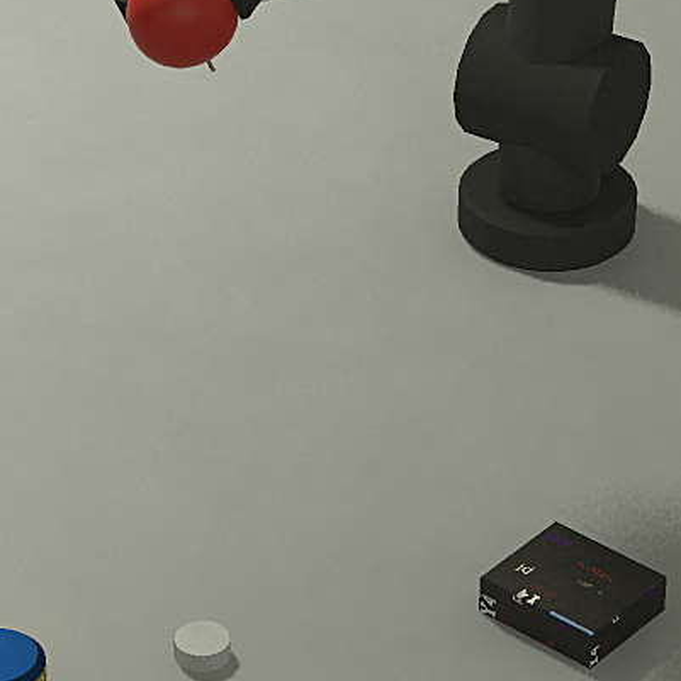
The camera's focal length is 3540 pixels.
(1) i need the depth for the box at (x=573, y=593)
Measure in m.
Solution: Roughly 2.09 m.
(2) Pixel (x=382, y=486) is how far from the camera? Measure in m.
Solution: Roughly 2.22 m.
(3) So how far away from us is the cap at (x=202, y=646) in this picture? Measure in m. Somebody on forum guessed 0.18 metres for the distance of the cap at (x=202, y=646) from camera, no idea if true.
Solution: Roughly 2.07 m.
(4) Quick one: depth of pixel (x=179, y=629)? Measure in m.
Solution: Roughly 2.08 m.
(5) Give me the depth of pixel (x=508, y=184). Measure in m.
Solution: Roughly 2.44 m.
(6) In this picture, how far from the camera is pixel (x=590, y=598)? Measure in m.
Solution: Roughly 2.09 m.
